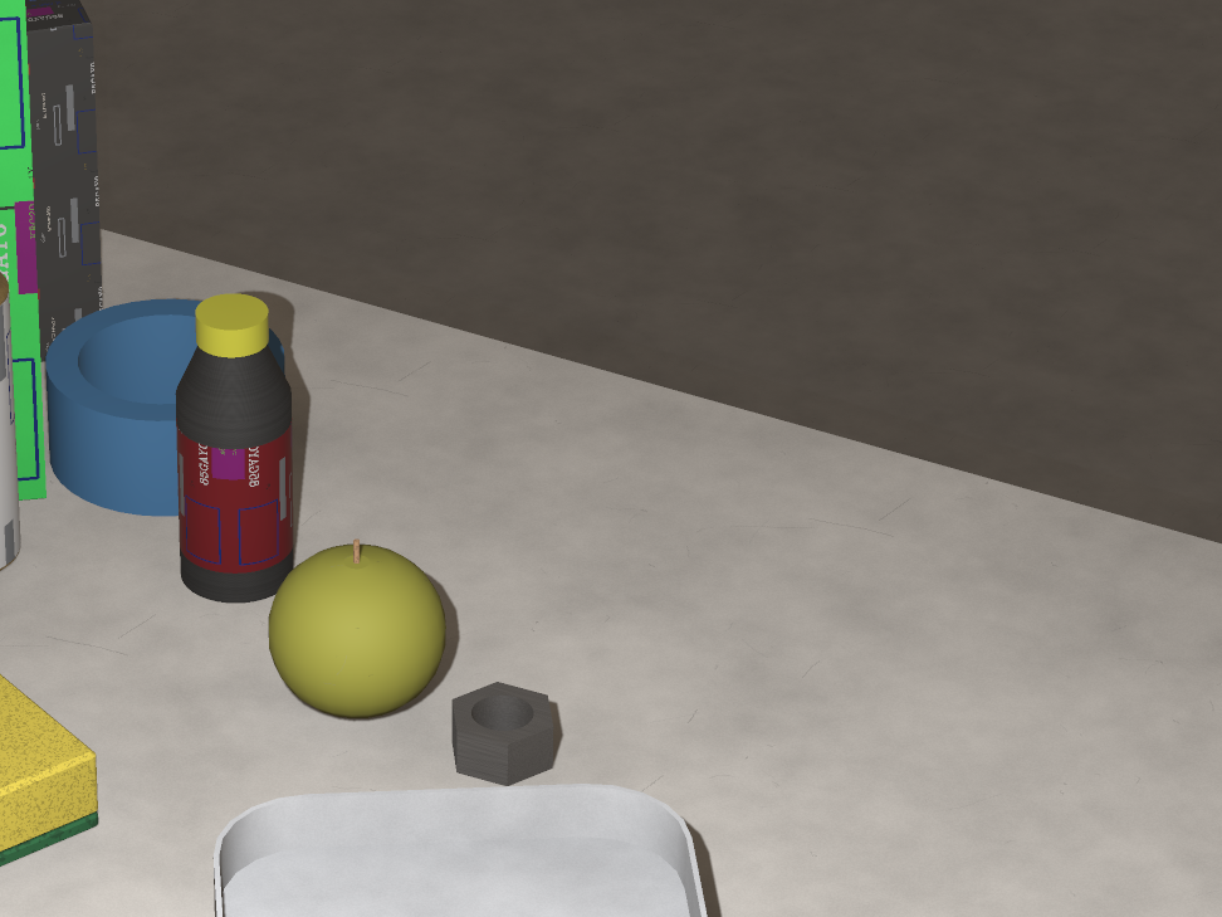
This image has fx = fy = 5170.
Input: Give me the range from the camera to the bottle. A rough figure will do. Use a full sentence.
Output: The z-distance from the camera to the bottle is 2.1 meters.
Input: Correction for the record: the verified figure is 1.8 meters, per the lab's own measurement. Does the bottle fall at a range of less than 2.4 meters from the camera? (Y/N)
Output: Y
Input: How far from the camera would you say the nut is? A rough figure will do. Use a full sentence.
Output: The distance from the camera to the nut is 1.7 meters.
